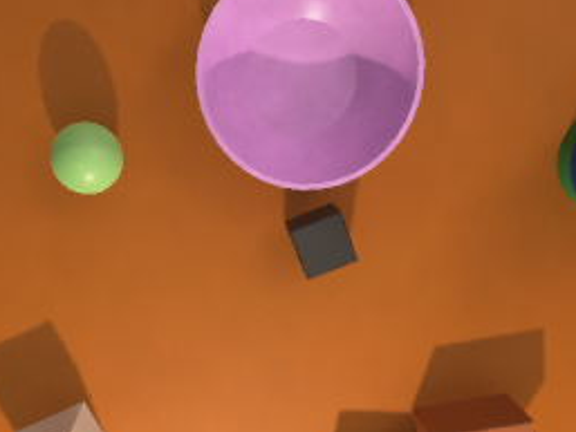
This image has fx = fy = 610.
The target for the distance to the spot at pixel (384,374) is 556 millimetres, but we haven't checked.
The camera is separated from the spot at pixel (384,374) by 408 millimetres.
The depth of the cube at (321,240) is 353 millimetres.
